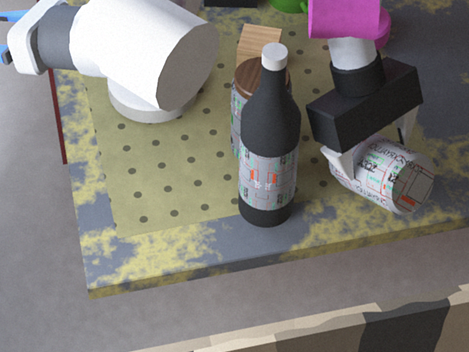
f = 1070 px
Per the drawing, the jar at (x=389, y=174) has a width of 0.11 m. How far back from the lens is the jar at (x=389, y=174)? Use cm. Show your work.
Actual size ≈ 11.0 cm (given)
Opposite edges: (352, 153), (429, 194)
Size in the image = √((429 - 352)² + (194 - 153)²) = 87 px
Distance from the camera = focal length · actual size / size in the image = 1070 · 11.0 / 87 = 135.3 cm
